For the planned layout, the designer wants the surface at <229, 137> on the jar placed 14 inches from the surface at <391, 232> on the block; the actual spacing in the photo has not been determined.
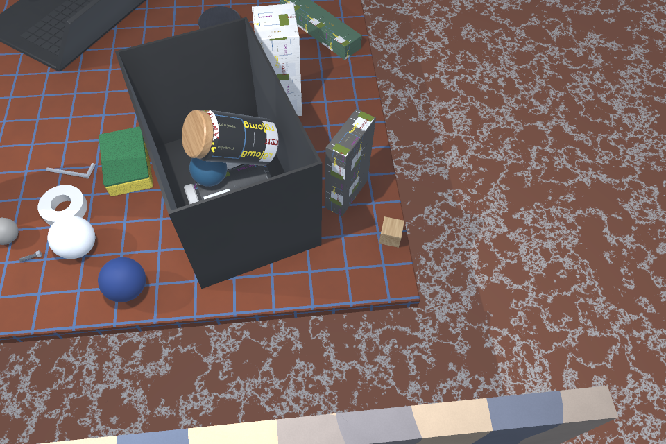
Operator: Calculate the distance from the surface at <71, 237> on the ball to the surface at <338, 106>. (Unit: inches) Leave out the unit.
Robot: 20.4
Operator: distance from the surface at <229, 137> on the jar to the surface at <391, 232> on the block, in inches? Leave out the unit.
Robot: 11.4
